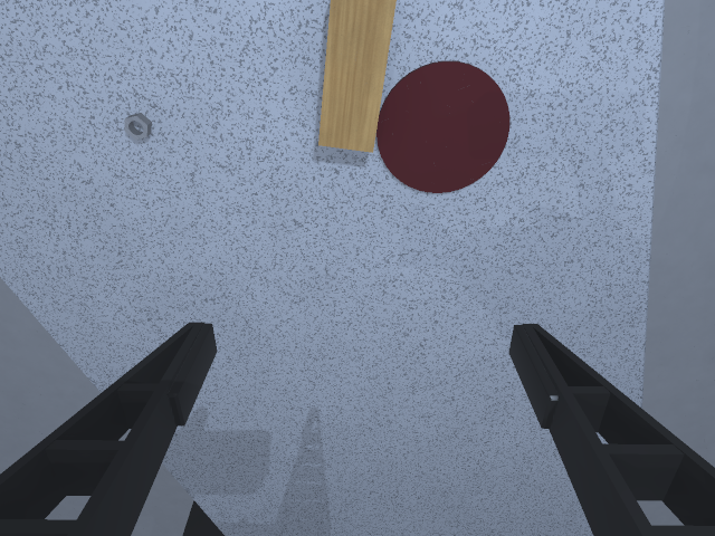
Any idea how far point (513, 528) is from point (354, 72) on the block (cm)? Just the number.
64
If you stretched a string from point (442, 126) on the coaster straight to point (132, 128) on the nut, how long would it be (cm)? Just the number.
22.8
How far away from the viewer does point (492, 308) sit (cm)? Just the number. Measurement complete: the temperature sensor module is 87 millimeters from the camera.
44
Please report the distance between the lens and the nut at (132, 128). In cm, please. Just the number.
34.8
